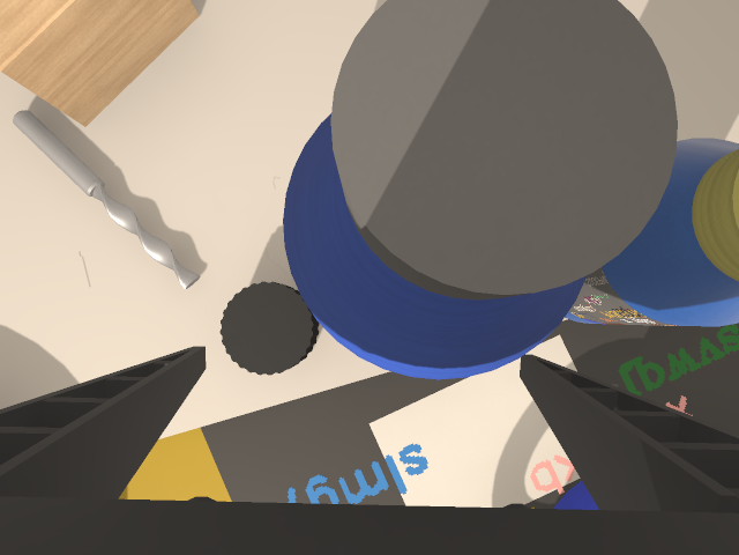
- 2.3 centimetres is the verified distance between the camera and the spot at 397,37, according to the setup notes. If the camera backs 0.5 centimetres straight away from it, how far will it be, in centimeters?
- 2.8 centimetres
